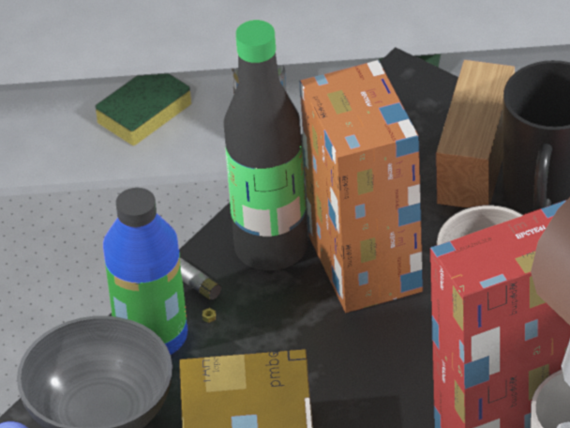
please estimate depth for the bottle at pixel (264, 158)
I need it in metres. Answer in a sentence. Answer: I'd estimate 2.41 m.
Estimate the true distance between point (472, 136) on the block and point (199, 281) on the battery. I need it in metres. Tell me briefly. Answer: About 0.25 m, straight-line.
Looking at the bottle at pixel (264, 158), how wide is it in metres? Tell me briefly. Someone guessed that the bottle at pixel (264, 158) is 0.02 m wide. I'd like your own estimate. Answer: Somewhere near 0.06 m.
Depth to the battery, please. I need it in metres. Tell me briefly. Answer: Close to 2.47 m.
